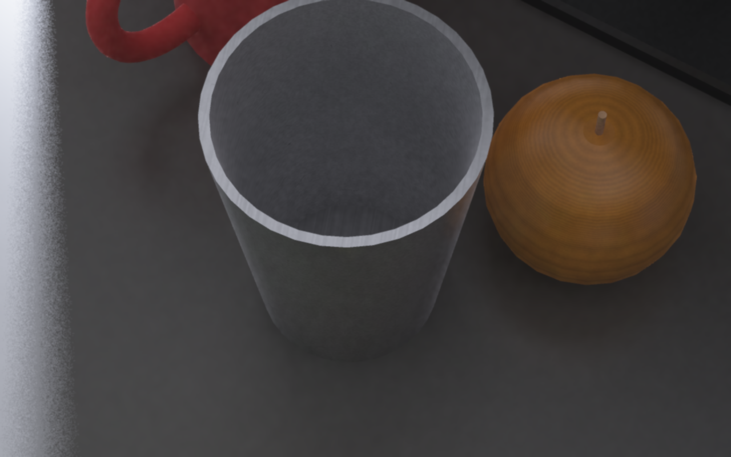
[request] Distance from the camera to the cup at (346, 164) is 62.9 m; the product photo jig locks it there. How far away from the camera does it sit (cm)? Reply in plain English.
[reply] 62.9 m can't be right. It looks like about 62.9 cm.
